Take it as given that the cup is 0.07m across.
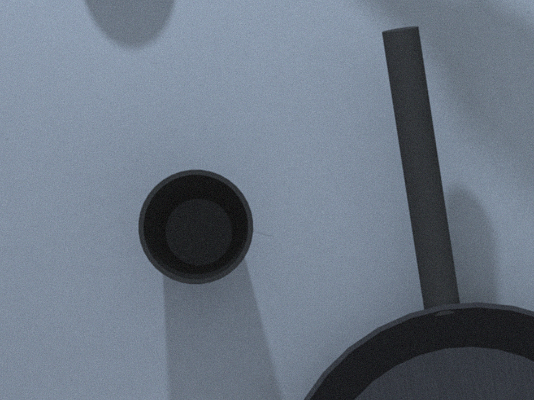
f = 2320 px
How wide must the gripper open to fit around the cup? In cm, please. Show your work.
Actual size ≈ 7.0 cm (as stated)
So the width is 7.0 cm.
